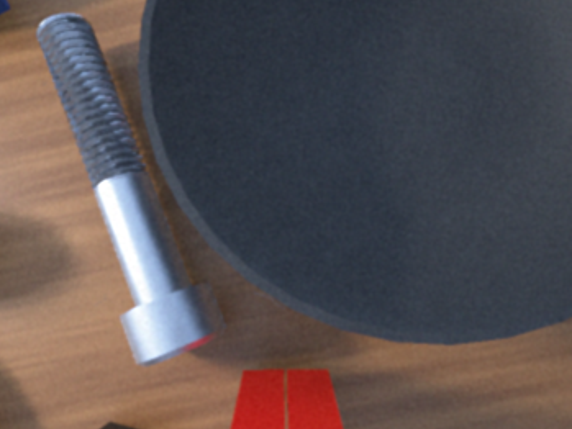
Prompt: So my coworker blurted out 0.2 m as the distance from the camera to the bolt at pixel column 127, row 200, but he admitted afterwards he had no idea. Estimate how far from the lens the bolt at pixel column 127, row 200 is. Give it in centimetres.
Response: approximately 14.7cm

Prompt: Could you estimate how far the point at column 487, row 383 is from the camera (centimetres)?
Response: approximately 15.7cm

